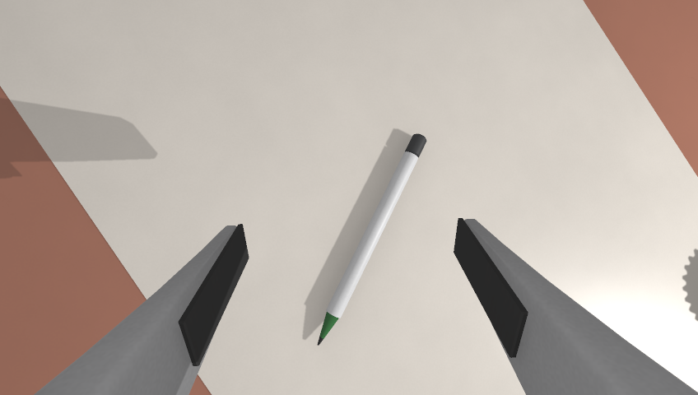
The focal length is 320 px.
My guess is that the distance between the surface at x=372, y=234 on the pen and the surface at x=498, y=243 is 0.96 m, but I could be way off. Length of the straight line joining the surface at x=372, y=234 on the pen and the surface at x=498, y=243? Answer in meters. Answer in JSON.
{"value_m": 0.08}

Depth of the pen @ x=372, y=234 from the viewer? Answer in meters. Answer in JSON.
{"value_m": 0.16}

